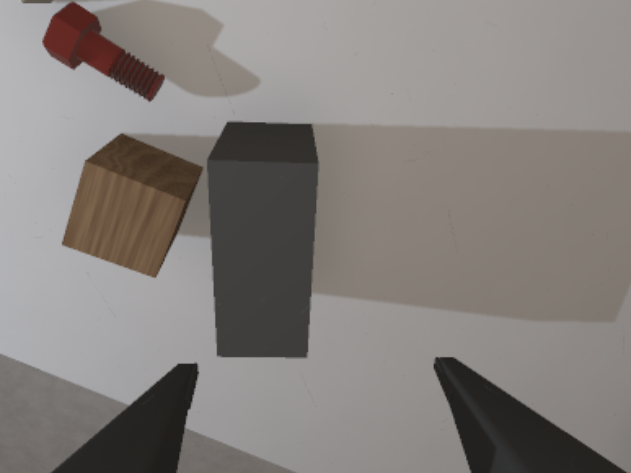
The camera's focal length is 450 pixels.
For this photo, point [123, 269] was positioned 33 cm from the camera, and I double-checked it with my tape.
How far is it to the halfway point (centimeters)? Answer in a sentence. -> That comes to 16.5 cm.
